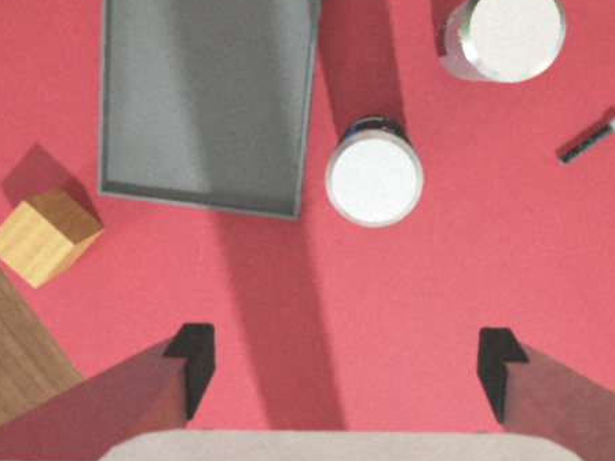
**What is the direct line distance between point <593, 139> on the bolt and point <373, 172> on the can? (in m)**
0.203

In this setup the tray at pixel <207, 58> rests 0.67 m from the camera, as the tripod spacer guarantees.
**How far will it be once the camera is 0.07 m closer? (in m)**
0.6

